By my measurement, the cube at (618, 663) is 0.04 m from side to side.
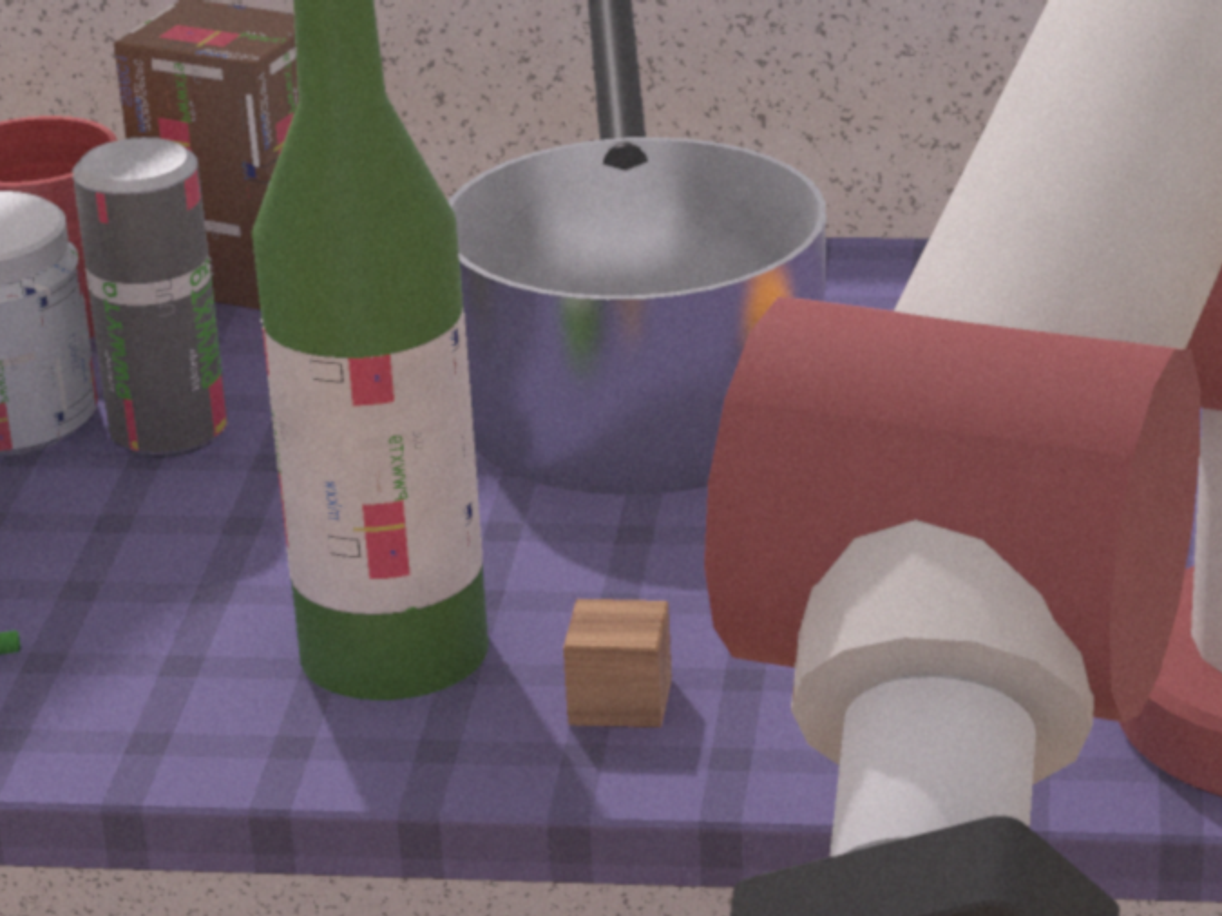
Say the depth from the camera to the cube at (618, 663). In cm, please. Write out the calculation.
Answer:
True span = 4.0 cm, as given
Edge pixels: (563, 663), (670, 663)
Apparent span = 670 − 563 = 107 px
Focal length ≈ 3390 px
Distance from the camera = focal length × true span / apparent span = 3390 × 4.0 / 107 = 126.7 cm
